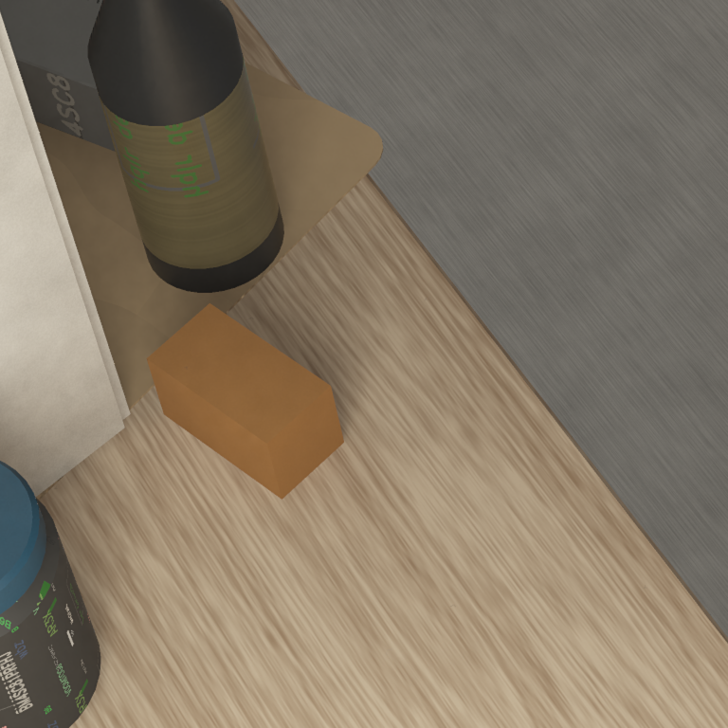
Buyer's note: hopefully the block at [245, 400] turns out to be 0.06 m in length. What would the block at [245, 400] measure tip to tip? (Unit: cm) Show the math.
Depth ≈ 116.1 cm
Edge pixels: (165, 341), (326, 457)
Span in the image = √((326 - 165)² + (457 - 341)²) = 198 px
Focal length ≈ 3080 px
True span = depth × span in the image / focal length = 116.1 × 198 / 3080 = 7.5 cm
